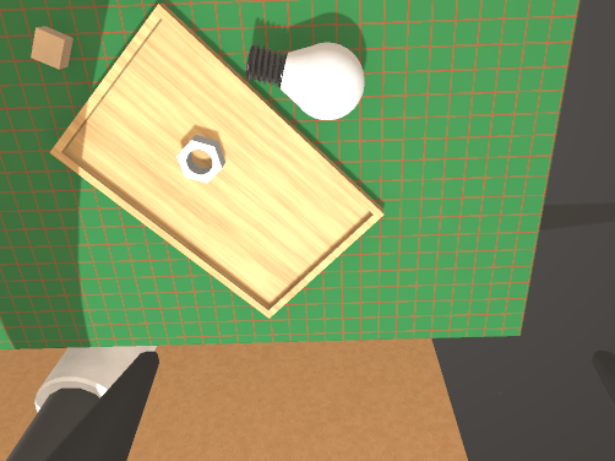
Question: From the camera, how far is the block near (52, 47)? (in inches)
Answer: 15

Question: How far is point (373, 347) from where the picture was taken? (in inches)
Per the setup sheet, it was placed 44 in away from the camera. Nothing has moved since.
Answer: 44

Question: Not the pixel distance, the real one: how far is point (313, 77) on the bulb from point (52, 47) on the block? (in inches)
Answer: 9

